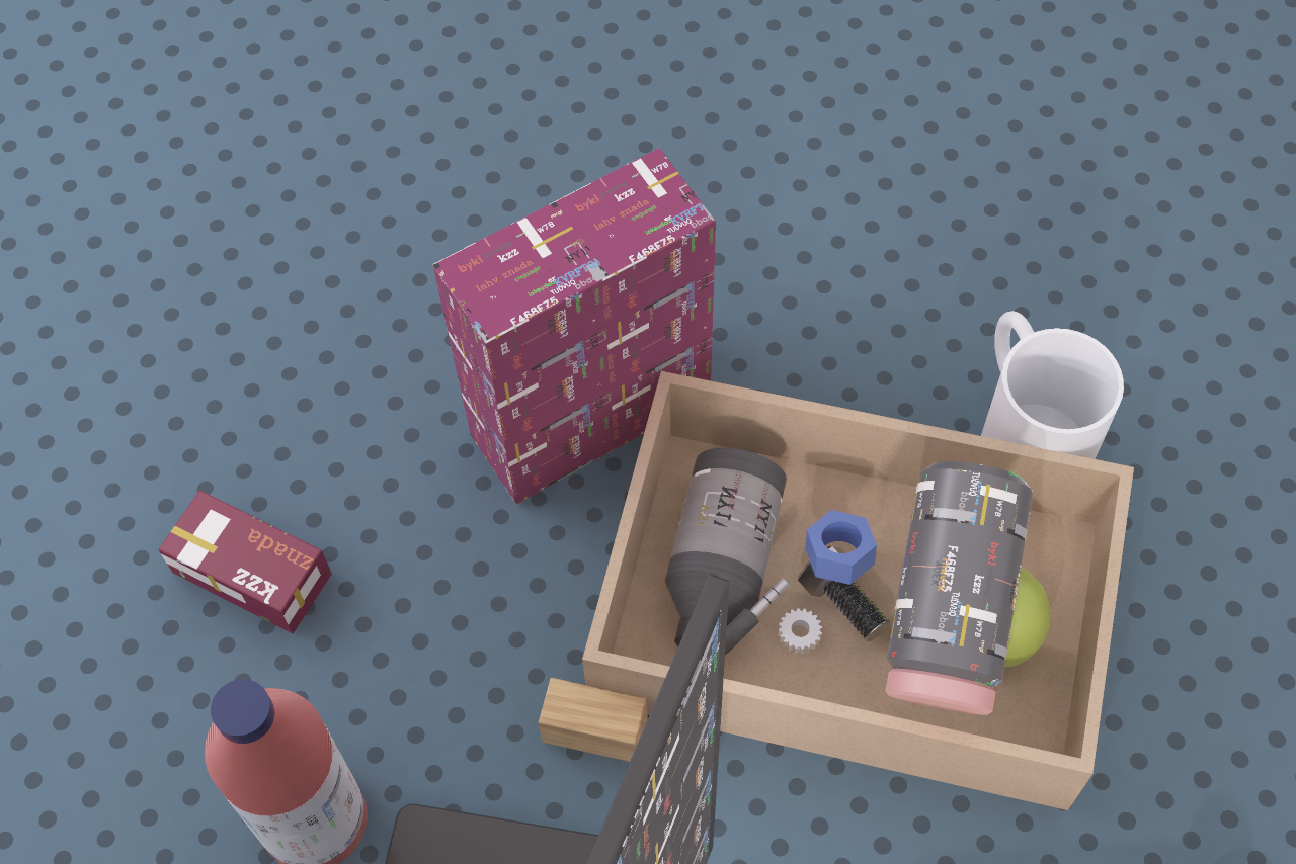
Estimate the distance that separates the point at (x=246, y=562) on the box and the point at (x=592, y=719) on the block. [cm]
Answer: 24.3
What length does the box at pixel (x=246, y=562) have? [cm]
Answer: 10
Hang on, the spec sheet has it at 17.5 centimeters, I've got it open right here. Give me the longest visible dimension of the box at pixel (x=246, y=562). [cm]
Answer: 17.5
